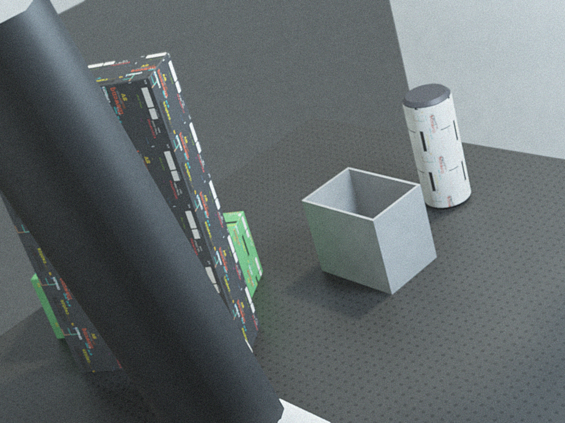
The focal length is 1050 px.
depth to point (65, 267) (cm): 58.1
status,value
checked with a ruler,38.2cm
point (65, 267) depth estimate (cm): 38.2
